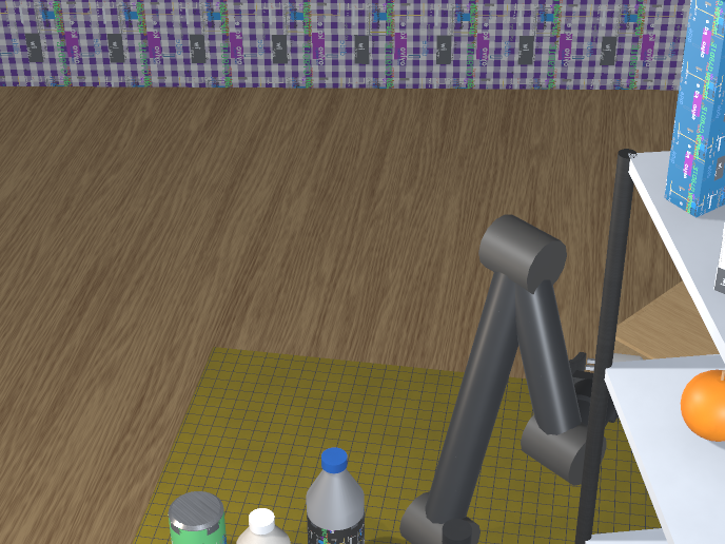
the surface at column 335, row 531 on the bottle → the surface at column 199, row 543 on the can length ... 0.164 m
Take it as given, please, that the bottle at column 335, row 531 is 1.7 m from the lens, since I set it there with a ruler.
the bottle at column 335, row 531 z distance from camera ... 1.7 m
